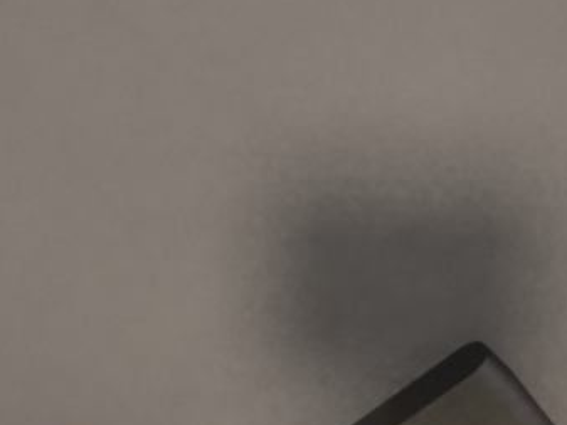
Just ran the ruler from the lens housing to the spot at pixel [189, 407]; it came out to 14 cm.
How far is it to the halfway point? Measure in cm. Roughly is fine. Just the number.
7
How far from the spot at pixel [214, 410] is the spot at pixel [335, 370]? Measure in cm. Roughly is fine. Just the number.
3
